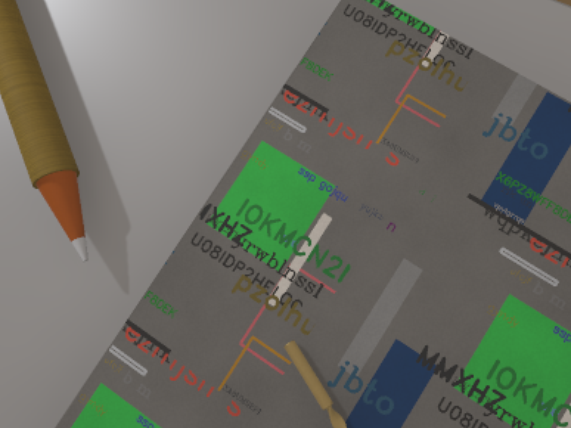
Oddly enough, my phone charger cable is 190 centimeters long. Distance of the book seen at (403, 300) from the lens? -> Approximately 19.5 centimeters.
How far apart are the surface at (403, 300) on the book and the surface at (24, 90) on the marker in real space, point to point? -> Approximately 16.6 centimeters.
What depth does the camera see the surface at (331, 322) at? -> Approximately 19.8 centimeters.
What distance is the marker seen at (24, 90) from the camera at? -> Approximately 23.4 centimeters.
